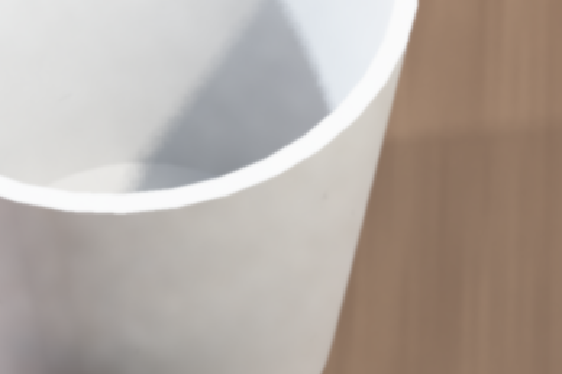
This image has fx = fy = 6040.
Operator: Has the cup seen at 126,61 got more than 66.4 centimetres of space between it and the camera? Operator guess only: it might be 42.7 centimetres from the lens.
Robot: Yes.
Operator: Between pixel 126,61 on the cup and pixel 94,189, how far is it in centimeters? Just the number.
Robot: 2.3
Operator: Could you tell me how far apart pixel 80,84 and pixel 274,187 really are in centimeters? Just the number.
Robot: 8.9
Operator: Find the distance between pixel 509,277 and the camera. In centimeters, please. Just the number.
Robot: 91.6
